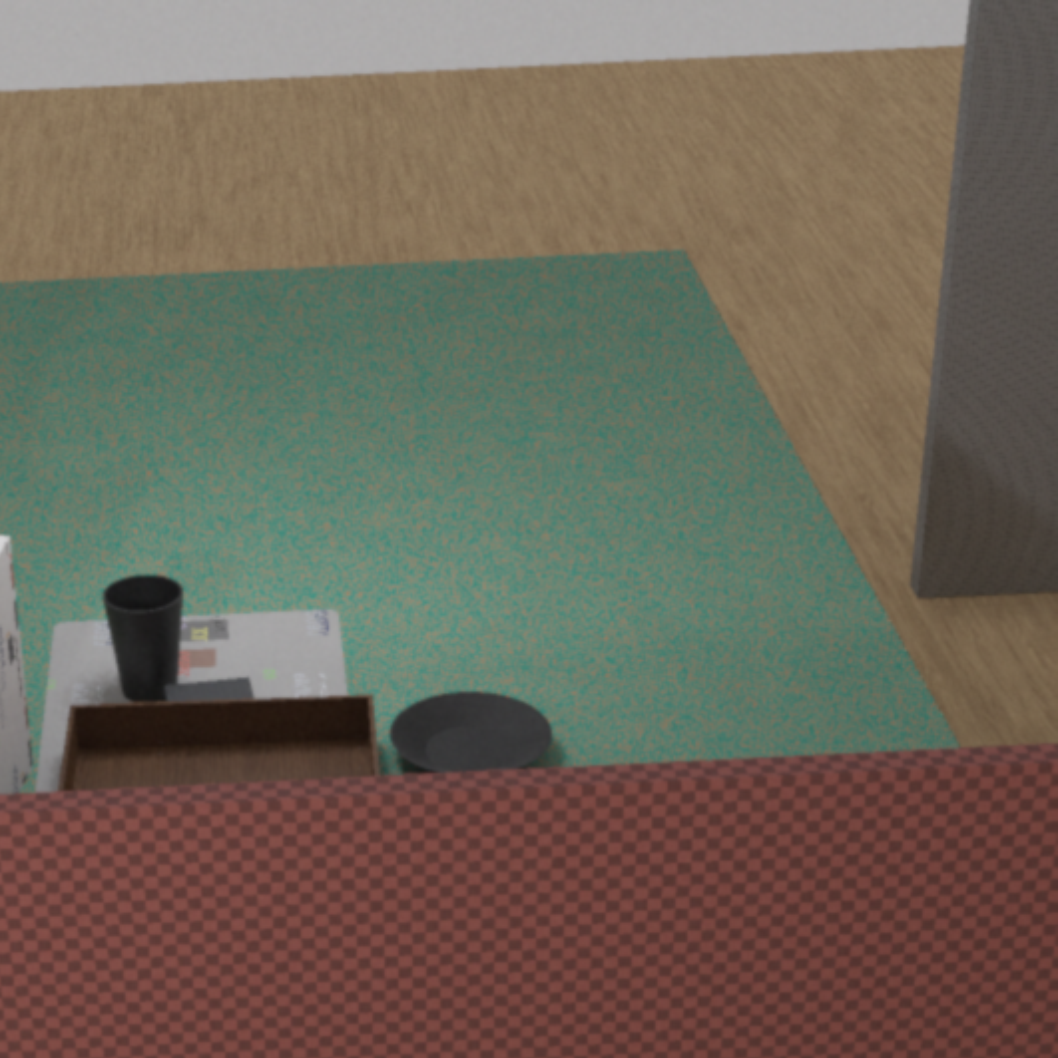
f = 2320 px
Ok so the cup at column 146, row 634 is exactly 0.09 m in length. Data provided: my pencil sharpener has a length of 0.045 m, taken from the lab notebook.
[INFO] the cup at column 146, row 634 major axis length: 0.09 m.
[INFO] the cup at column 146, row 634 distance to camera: 1.59 m.
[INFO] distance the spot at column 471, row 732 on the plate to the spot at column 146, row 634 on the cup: 0.23 m.
